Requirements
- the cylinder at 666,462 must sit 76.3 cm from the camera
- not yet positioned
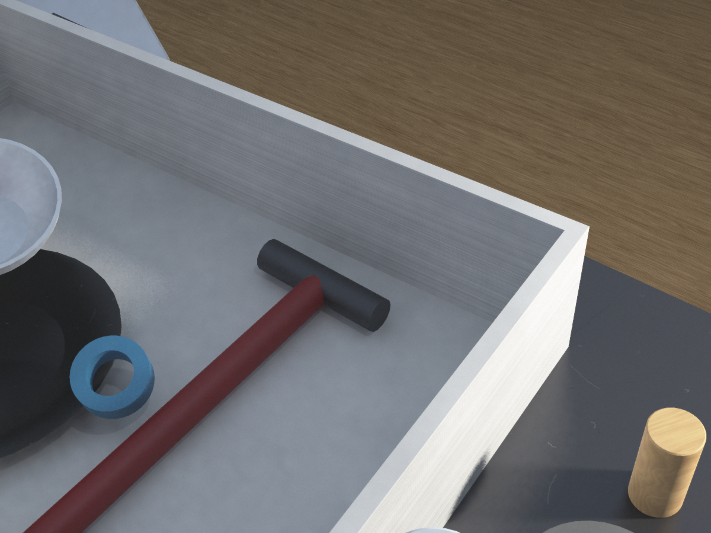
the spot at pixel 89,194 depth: 84.8 cm.
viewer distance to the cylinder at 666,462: 56.7 cm.
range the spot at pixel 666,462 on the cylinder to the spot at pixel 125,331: 39.7 cm.
